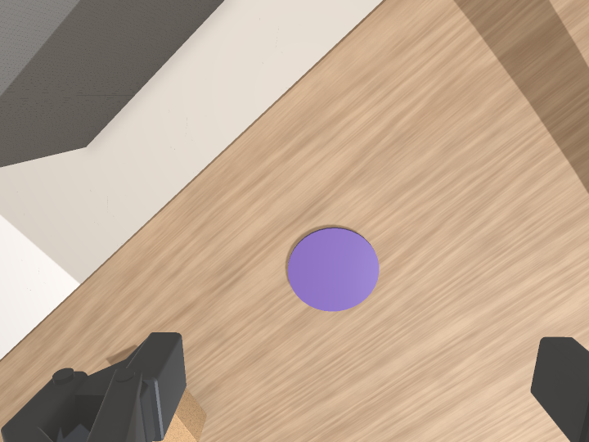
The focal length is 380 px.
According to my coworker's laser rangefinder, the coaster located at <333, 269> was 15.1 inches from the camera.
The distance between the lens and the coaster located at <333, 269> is 15.1 inches.
